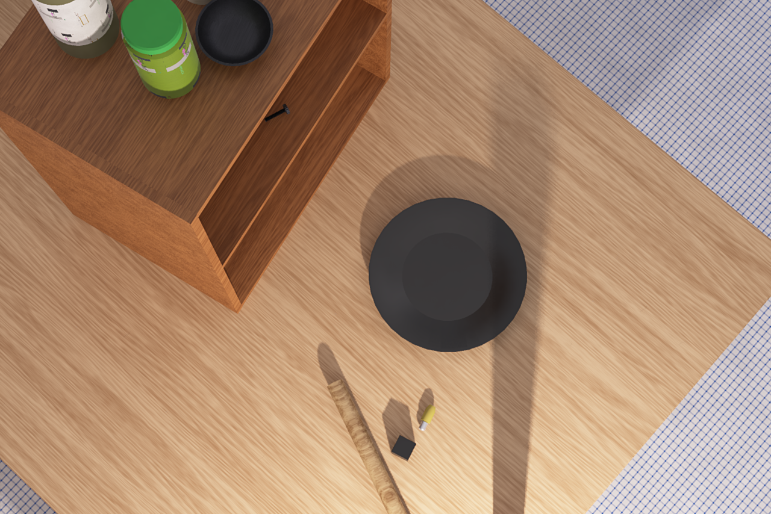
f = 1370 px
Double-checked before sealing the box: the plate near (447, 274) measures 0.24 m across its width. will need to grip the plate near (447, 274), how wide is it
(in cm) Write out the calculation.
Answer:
Physical span = 24.0 cm (given)
No estimate is needed, so the answer is 24.0 cm.
